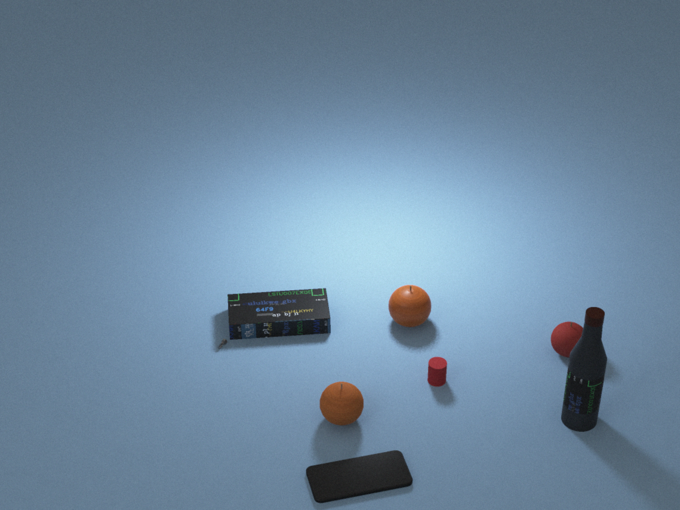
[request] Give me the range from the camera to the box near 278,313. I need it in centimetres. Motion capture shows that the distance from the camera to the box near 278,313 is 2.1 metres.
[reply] 210 cm
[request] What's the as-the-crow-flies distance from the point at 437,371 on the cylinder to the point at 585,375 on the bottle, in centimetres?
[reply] approximately 25 cm
